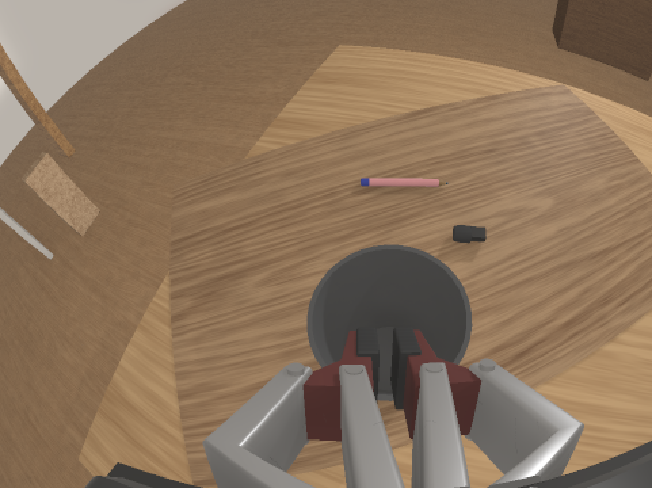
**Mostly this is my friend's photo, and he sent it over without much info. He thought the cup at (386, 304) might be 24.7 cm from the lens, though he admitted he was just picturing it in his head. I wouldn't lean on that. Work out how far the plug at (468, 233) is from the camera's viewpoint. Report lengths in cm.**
29.4 cm.

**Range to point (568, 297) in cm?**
25.5 cm.

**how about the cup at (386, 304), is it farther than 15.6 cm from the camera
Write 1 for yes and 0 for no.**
1

